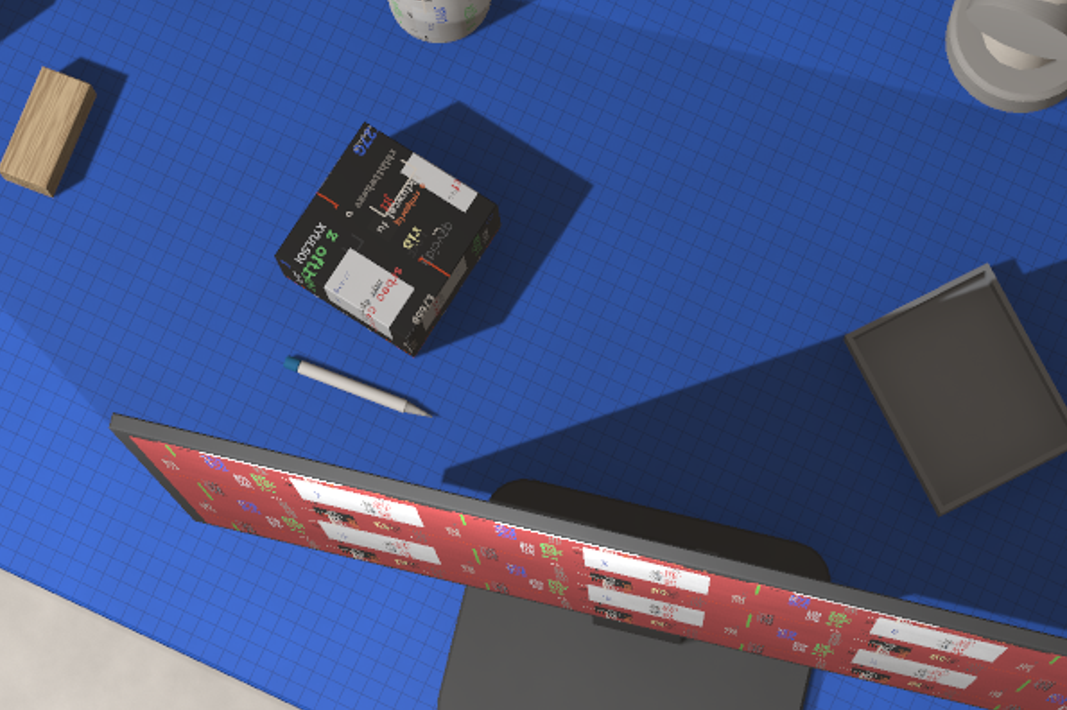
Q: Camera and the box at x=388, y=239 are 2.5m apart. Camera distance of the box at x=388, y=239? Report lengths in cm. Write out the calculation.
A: Depth = 250.0 cm (as stated)
Answer: 250.0 cm
